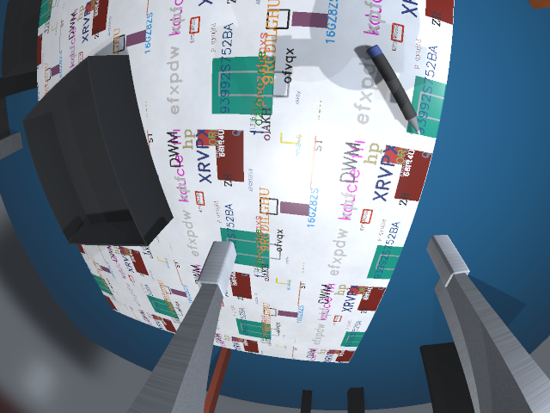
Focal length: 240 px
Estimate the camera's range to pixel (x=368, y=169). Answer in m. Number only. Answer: 0.216
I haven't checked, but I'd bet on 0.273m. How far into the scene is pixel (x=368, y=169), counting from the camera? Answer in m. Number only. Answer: 0.216
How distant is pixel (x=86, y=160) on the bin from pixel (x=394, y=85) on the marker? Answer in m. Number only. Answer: 0.388
